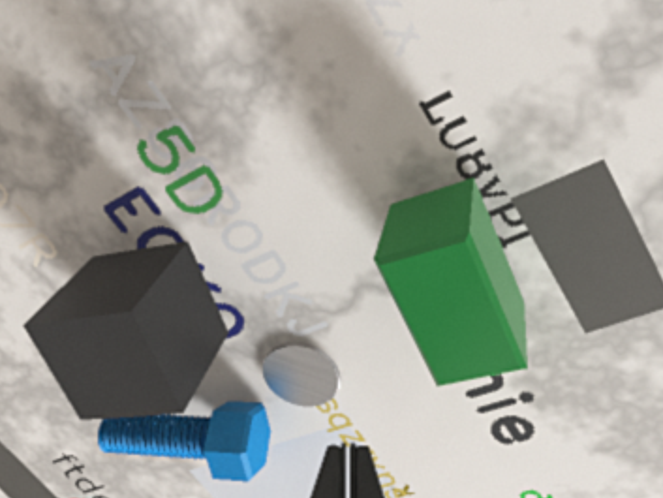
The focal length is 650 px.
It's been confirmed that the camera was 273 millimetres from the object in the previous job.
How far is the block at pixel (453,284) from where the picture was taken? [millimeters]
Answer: About 125 millimetres.
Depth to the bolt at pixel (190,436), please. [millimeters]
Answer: About 187 millimetres.
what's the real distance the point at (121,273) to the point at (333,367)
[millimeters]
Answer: About 60 millimetres.
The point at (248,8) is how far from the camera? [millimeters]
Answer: About 131 millimetres.
